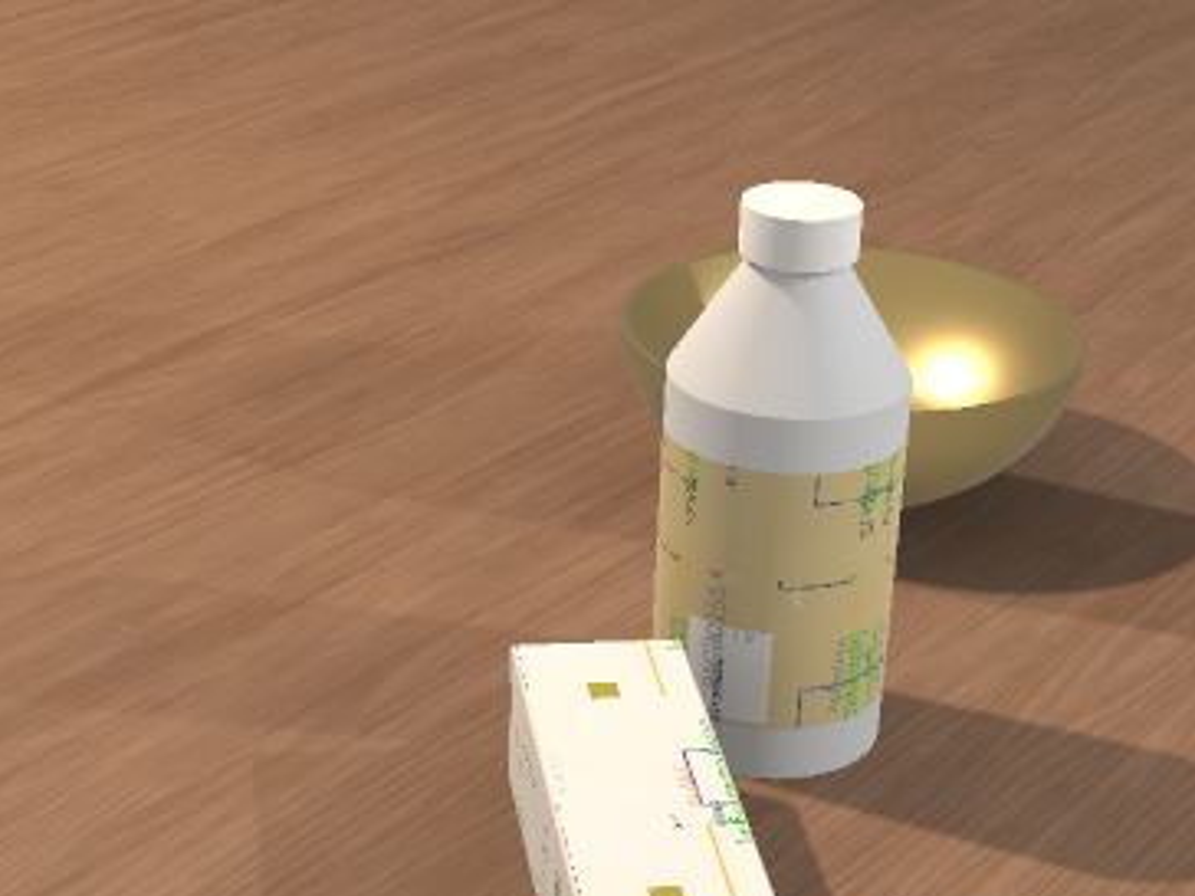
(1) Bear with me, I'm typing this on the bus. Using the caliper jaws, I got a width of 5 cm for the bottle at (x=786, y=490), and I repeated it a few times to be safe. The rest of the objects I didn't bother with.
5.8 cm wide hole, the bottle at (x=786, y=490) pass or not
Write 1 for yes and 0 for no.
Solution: 1
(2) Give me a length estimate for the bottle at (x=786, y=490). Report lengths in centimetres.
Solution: 12.6 cm
